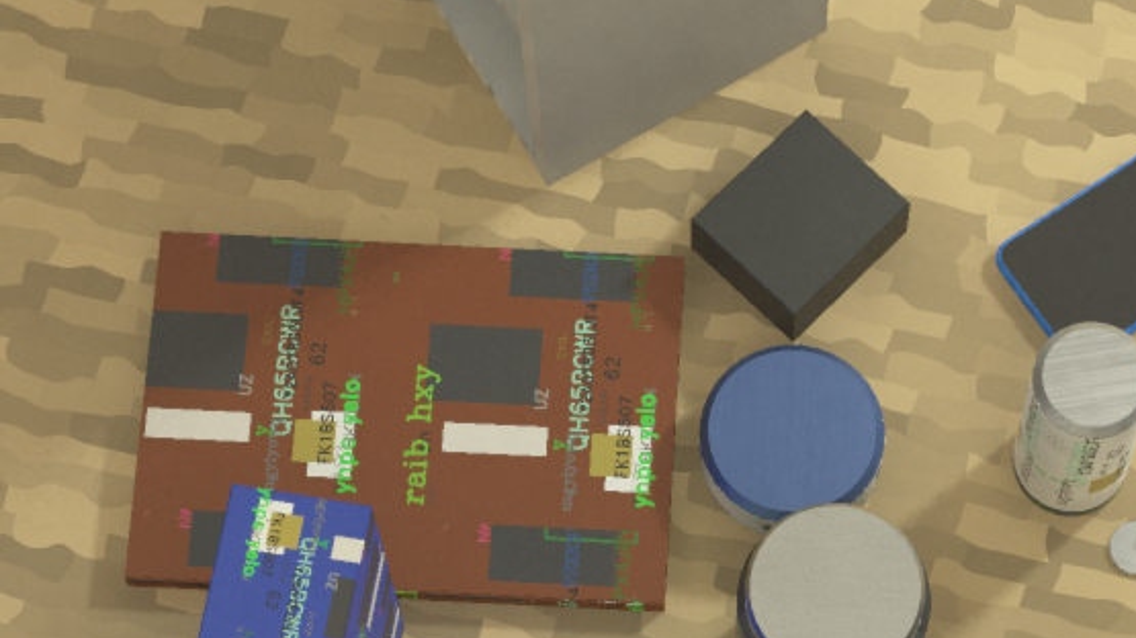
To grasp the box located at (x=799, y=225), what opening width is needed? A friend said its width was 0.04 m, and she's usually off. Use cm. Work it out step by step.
Distance ~ 195.4 cm
Edges: (735, 288), (863, 161)
Size in pixels = sqrt((863 - 735)**2 + (288 - 161)**2) = 180 px
Focal length ~ 4200 px
Physical size = distance * size in pixels / focal length = 195.4 * 180 / 4200 = 8.4 cm
